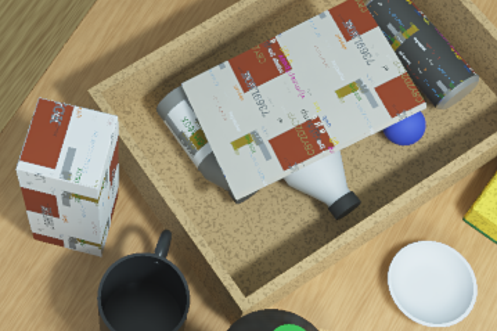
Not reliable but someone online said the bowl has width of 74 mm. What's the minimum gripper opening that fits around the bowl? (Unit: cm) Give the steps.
Distance from the camera ≈ 102.0 cm
Opposite edges: (400, 252), (464, 316)
Span in the image = sqrt((464 - 400)^2 + (316 - 252)^2) = 91 px
Focal length ≈ 1060 px
Physical span = distance from the camera * span in the image / focal length = 102.0 * 91 / 1060 = 8.8 cm
